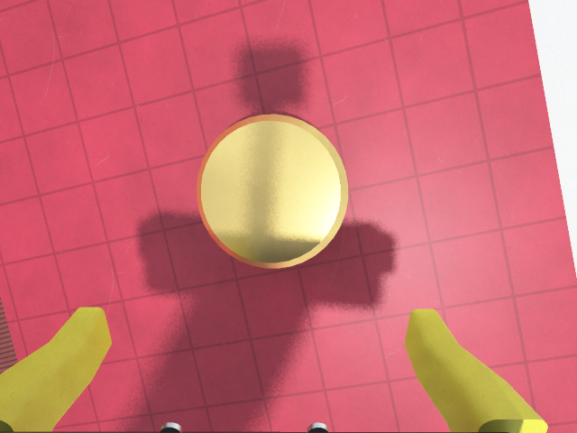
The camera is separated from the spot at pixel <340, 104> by 242 millimeters.
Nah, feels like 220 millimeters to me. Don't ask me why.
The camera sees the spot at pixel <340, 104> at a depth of 242 millimeters.
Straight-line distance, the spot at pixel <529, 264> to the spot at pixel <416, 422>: 120 millimeters.
